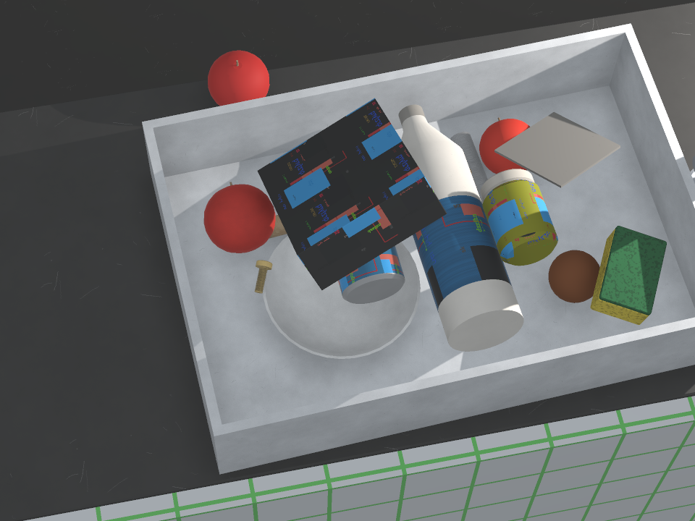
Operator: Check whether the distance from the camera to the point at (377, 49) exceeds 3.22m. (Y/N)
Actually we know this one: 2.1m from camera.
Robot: N.
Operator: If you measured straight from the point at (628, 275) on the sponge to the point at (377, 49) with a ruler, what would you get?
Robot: Around 0.71m.
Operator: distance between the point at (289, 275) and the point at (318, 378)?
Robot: Around 0.1m.
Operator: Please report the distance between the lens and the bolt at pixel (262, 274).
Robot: Around 1.5m.
